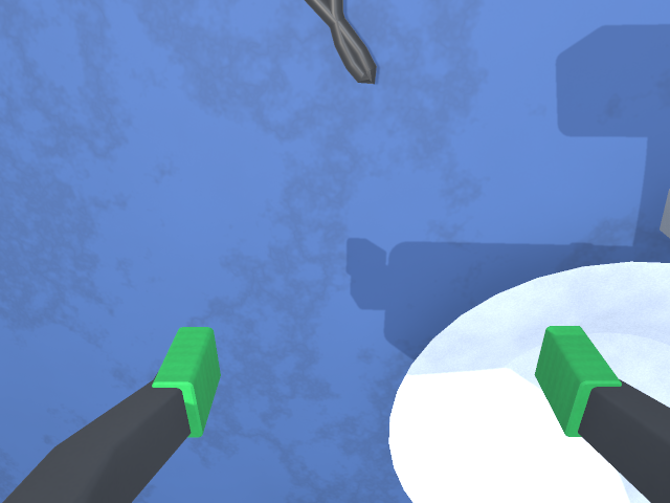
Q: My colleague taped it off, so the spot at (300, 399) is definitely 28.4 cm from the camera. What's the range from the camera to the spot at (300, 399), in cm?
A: 28.4cm
